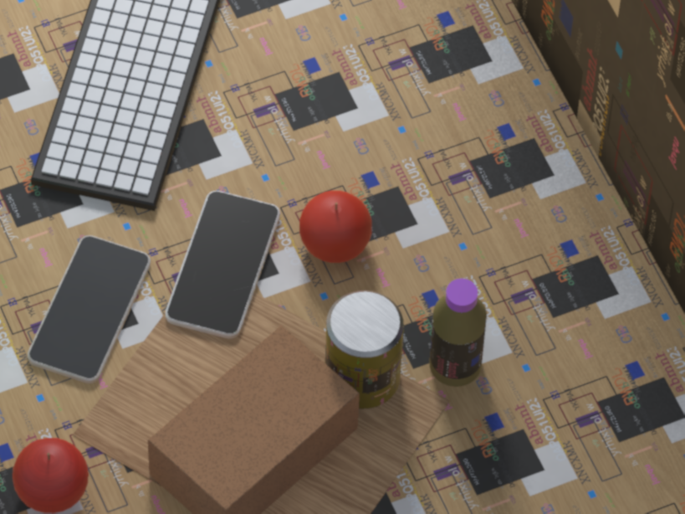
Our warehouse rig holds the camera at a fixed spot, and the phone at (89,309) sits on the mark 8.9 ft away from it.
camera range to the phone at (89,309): 8.9 ft
